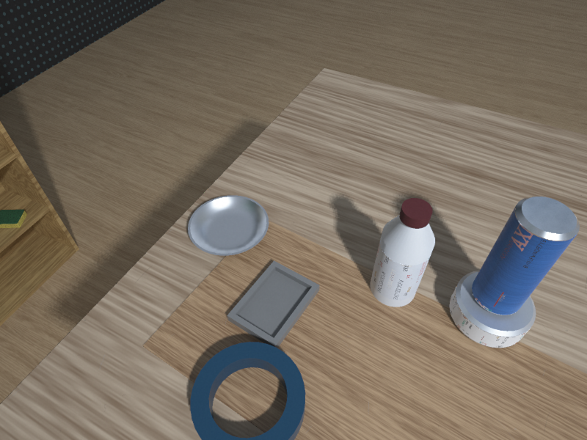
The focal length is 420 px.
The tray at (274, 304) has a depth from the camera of 500 mm.
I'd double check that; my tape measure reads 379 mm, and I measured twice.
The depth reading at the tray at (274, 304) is 379 mm.
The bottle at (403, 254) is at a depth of 325 mm.
